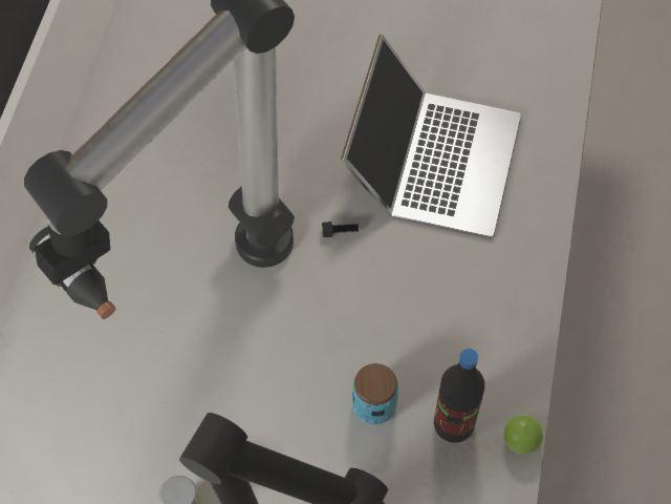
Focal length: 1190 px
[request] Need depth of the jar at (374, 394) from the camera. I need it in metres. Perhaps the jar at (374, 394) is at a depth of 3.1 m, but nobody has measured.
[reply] I'd say 2.13 m.
